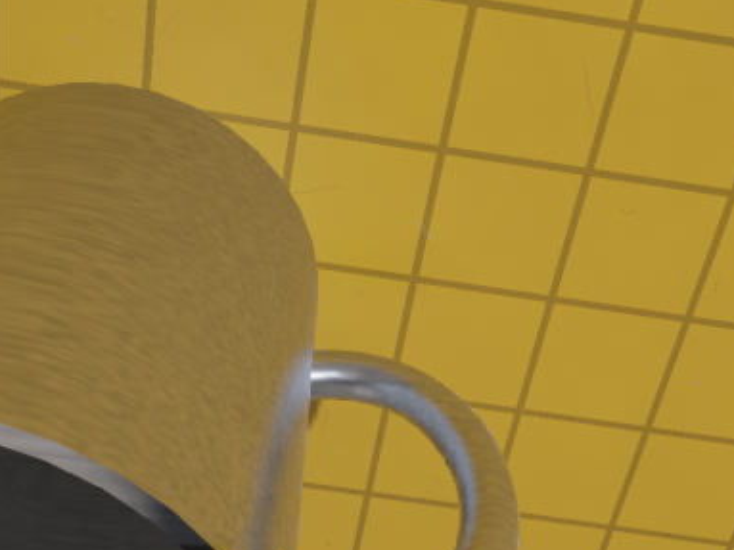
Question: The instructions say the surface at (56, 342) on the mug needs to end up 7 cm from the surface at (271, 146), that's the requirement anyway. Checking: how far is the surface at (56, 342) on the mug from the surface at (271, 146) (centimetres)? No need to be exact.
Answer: 9 cm.

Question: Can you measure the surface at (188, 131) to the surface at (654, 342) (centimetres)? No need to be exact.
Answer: 11 cm.

